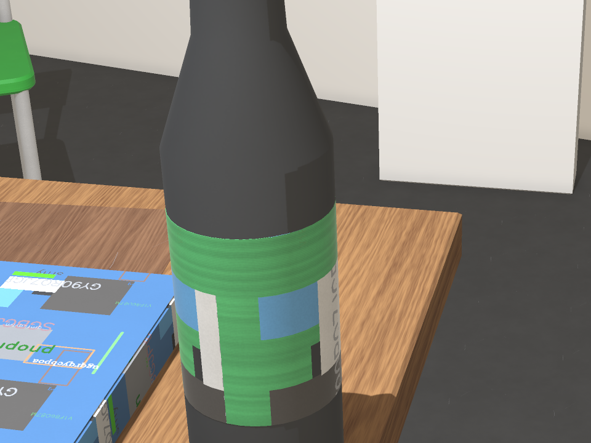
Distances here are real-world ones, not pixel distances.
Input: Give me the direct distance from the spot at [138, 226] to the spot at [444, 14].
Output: 2103 millimetres
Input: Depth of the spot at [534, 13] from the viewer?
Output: 2640 millimetres
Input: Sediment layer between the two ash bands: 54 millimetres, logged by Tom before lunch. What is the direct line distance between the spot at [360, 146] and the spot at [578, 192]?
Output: 582 millimetres
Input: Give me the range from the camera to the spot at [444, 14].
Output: 2695 millimetres
